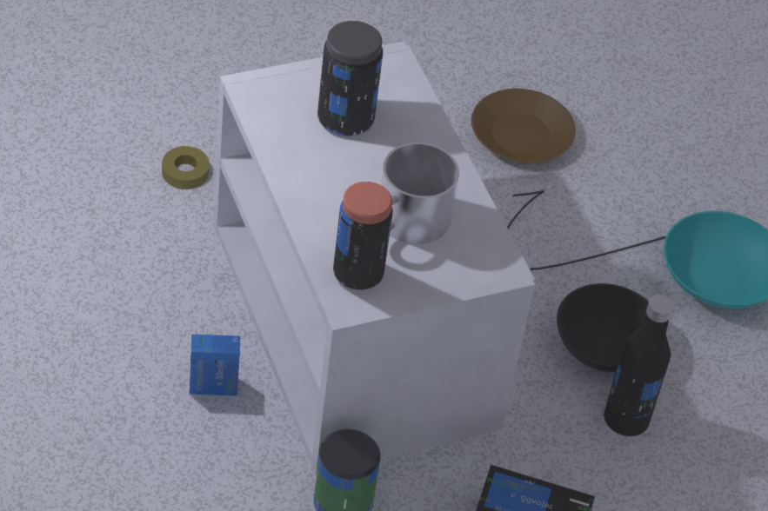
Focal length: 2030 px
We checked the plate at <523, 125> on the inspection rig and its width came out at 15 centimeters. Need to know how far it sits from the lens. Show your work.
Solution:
Actual span: about 15.0 cm (as stated)
Edge pixels: (471, 125), (574, 125)
Span in the image = 574 - 471 = 103 px
Depth = focal length * actual span / span in the image = 2030 * 15.0 / 103 = 295.6 cm
